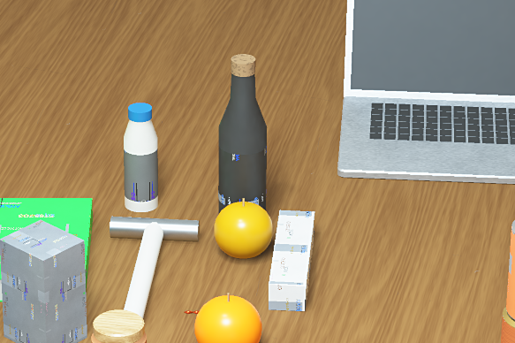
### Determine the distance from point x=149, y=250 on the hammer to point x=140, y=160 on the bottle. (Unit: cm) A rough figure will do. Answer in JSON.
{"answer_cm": 15}

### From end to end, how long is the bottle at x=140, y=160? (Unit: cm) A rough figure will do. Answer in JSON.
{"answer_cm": 14}

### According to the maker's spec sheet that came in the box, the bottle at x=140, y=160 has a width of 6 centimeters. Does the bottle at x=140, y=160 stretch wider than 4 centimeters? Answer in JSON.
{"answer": true}

